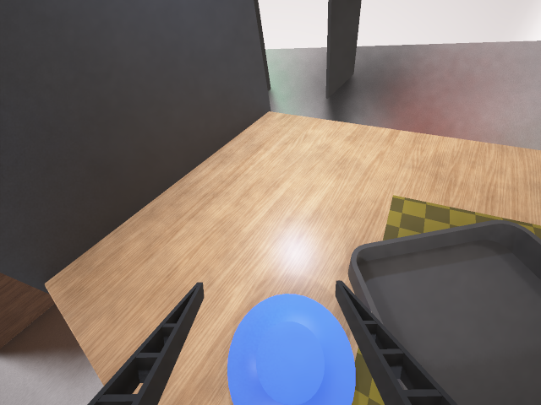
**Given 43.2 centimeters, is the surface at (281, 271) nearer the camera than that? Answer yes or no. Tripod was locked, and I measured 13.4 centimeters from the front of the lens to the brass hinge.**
Yes

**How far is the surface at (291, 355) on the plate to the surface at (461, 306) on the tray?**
22.8 centimeters

